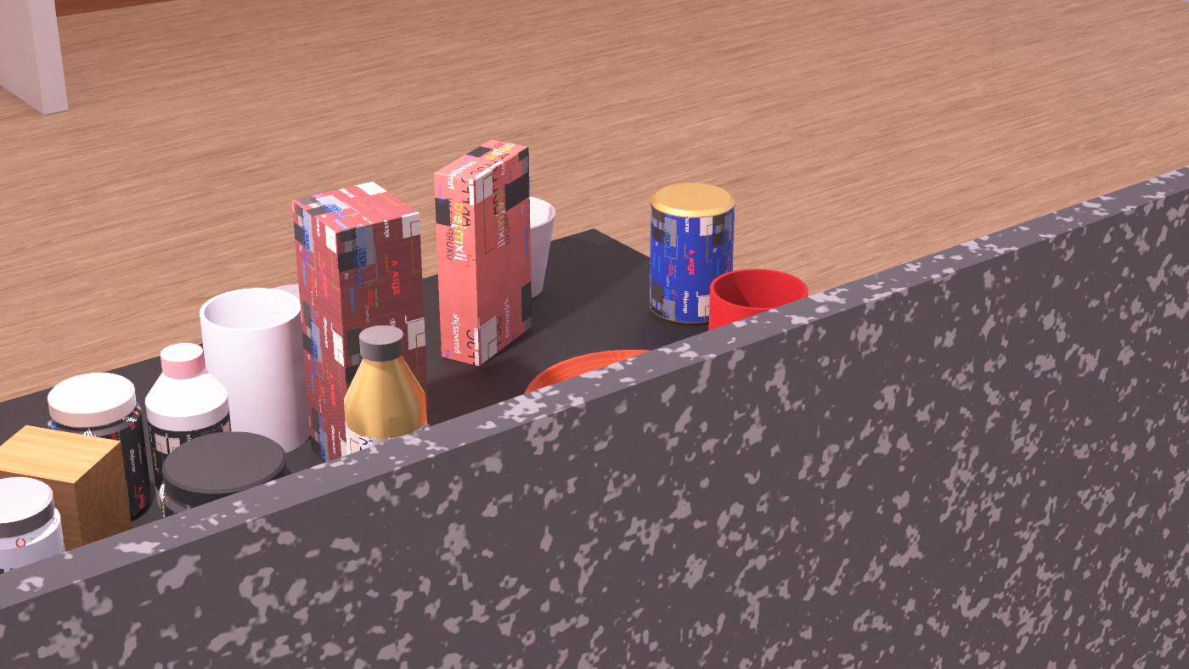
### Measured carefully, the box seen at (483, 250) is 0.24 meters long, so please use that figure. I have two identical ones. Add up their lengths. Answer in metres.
0.48 meters

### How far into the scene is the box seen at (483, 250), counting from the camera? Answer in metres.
Around 2.06 meters

